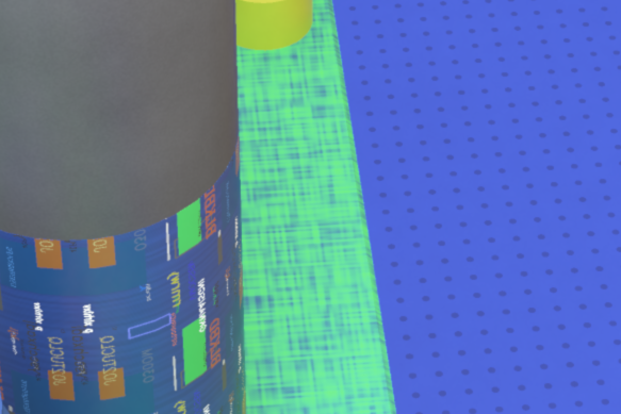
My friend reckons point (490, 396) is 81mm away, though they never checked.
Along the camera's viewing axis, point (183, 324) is 726mm out.
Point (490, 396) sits 2127mm from the camera.
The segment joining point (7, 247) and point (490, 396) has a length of 1456mm.
